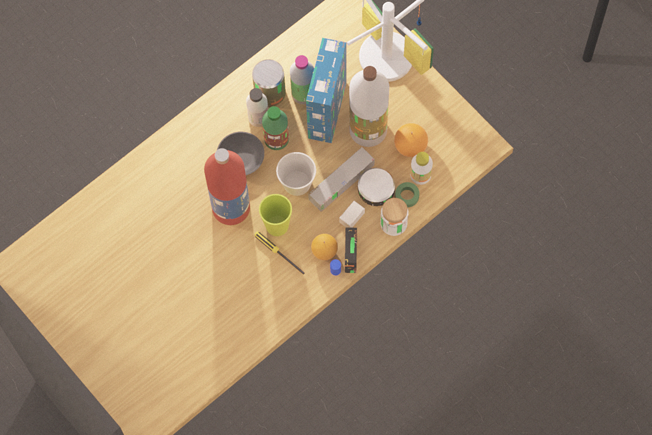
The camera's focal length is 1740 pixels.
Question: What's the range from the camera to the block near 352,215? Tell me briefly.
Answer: The depth is 3.94 m.

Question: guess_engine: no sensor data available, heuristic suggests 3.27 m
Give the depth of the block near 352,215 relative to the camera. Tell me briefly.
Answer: That's 3.94 m.

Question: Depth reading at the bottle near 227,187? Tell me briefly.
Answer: The bottle near 227,187 sits about 3.75 m away.

